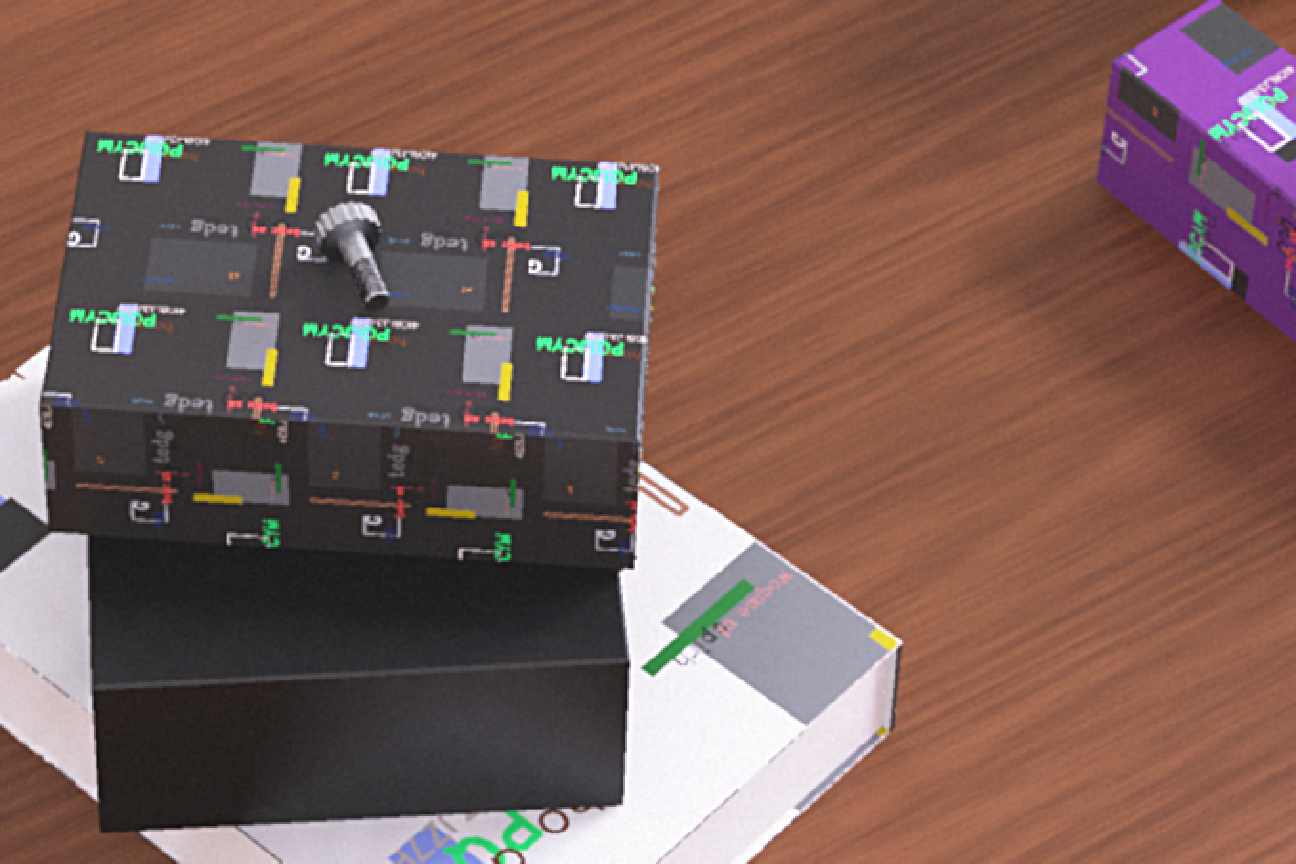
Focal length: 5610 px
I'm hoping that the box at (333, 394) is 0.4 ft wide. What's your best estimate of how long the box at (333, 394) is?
0.4 ft
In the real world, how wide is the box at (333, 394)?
0.3 ft
